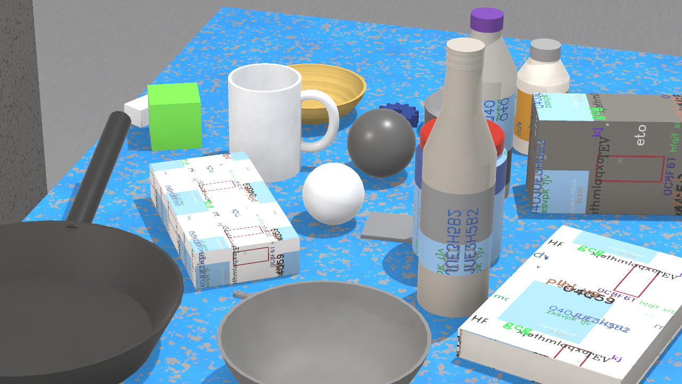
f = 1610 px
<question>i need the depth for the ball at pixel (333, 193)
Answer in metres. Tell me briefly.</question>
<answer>1.44 m or so.</answer>
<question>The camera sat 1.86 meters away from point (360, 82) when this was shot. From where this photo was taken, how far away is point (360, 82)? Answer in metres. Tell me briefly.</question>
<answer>Based on your figure, 1.86 m.</answer>
